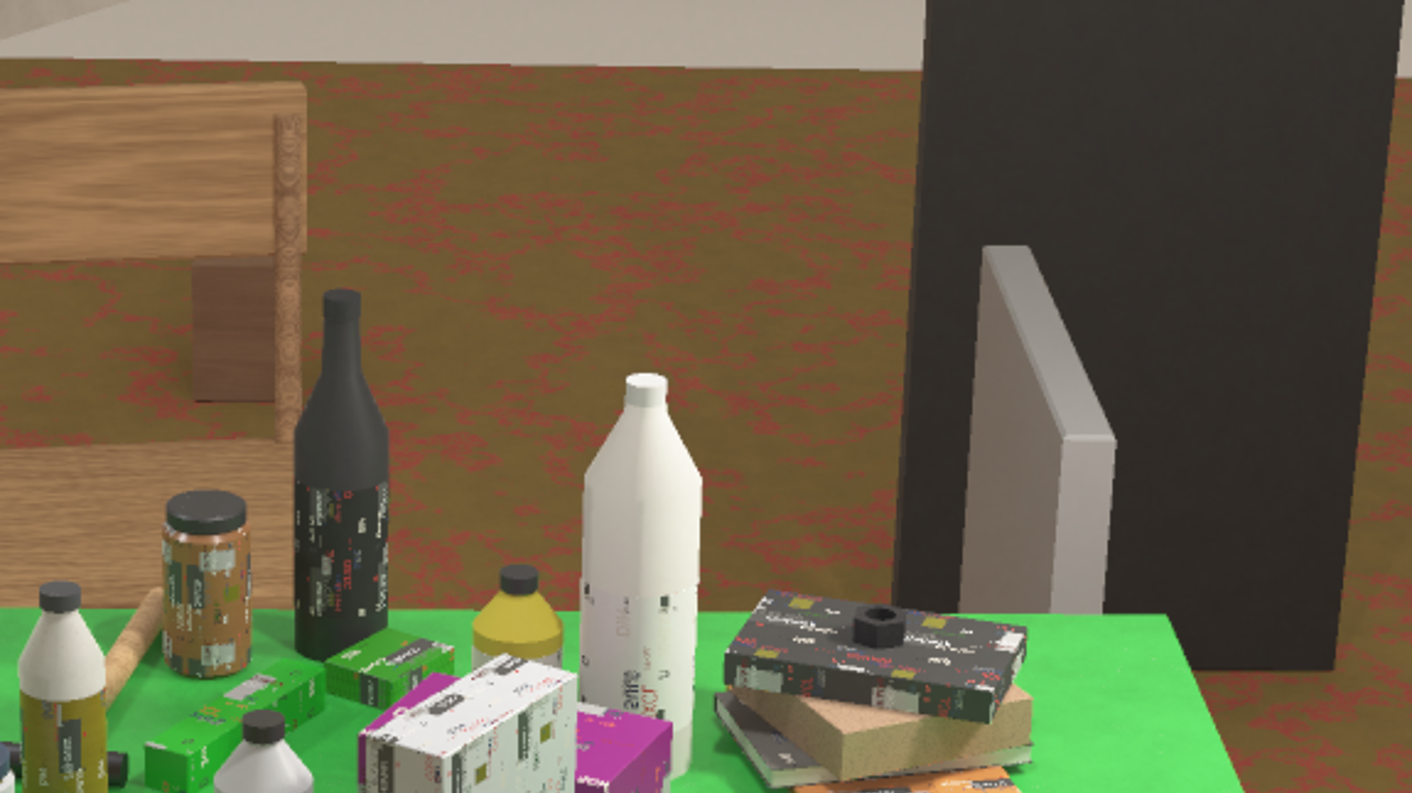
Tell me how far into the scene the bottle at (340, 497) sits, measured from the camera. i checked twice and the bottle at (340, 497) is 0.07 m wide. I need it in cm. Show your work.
Physical size = 7.0 cm (given)
Opposite edges: (295, 476), (386, 476)
Size in pixels = 386 - 295 = 91 px
Focal length ≈ 4130 px
Depth = focal length · physical size / size in pixels = 4130 · 7.0 / 91 = 317.7 cm
